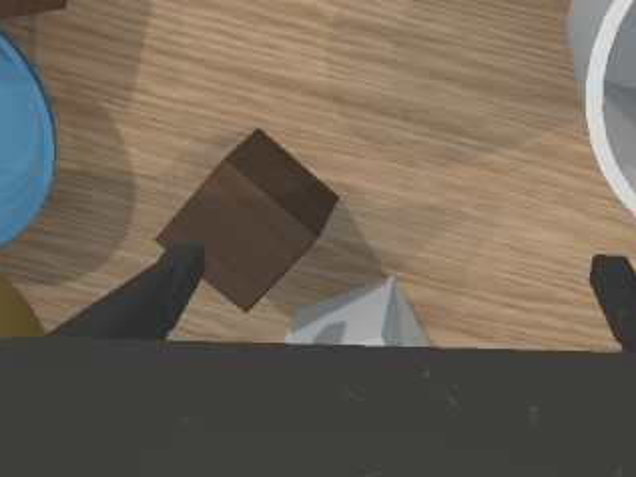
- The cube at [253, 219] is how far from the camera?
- 219 millimeters
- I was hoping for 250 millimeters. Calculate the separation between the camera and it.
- 219 millimeters
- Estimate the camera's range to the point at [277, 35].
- 232 millimeters
